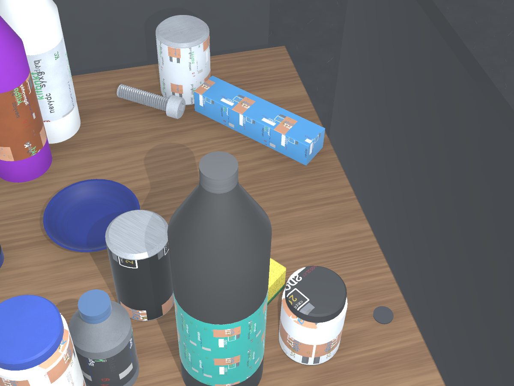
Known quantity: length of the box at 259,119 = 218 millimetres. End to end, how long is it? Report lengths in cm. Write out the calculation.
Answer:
Real size = 21.8 cm (as stated)
No estimate is needed, so the answer is 21.8 cm.
